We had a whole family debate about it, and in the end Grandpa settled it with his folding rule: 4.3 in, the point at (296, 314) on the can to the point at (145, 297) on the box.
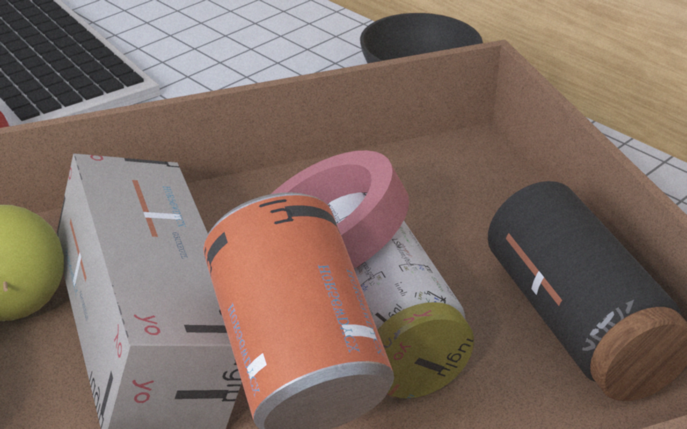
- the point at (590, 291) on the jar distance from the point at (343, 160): 7.1 in
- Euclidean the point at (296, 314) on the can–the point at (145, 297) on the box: 4.3 in
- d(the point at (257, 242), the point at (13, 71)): 18.6 in
